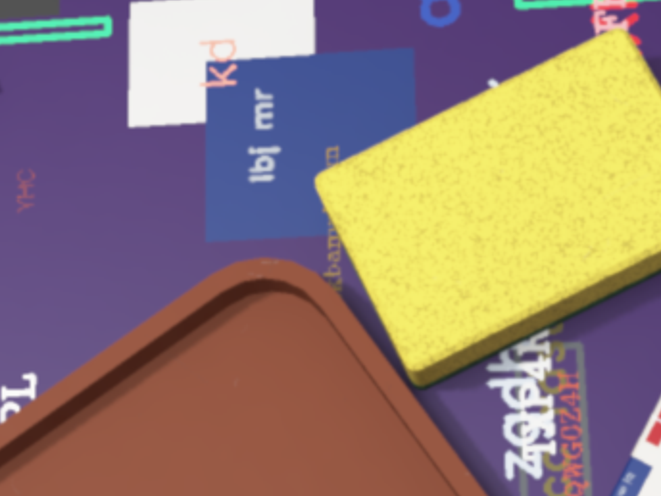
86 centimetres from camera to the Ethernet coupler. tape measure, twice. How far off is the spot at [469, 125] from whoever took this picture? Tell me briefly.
Estimated at 58.4 centimetres.
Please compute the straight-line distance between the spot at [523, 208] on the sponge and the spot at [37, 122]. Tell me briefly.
They're about 17.7 centimetres apart.
